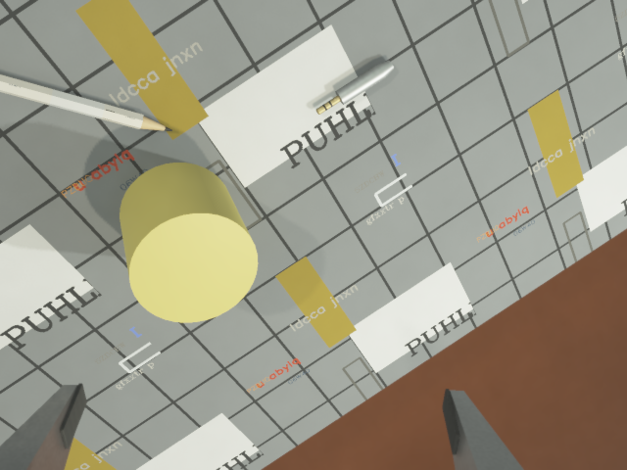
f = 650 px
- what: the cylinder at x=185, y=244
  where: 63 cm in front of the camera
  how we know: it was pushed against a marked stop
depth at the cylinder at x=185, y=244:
63 cm
